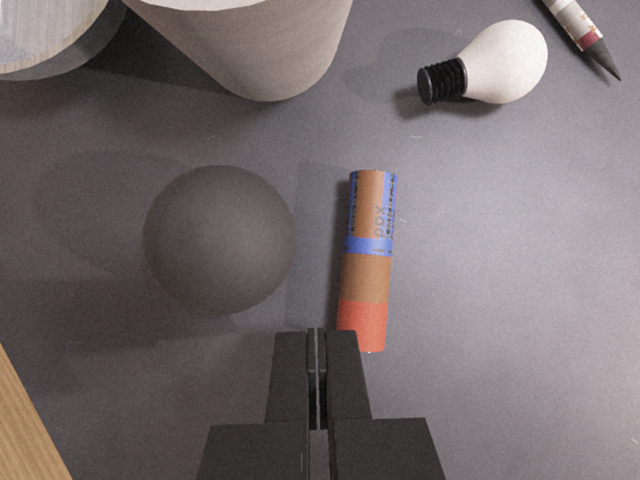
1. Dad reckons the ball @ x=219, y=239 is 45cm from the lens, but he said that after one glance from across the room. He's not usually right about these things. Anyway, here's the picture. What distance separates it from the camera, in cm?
11cm, roughly.
